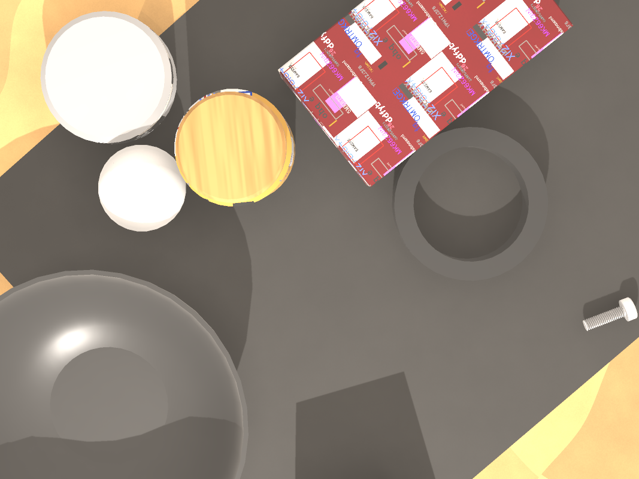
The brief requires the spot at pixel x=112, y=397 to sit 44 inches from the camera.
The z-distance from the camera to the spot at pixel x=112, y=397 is 30.6 inches.
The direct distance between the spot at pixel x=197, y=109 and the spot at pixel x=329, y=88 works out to 3.9 inches.
